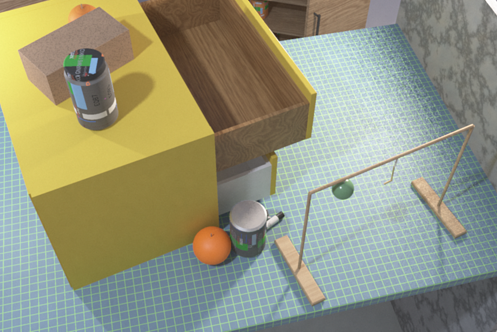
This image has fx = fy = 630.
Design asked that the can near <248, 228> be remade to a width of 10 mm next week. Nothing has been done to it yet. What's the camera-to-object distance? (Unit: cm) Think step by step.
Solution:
Physical span ≈ 7.0 cm
Edges: (230, 228), (266, 228)
Apparent span = 266 - 230 = 36 px
Distance from the camera = focal length × physical span / apparent span = 630 × 7.0 / 36 = 122.5 cm
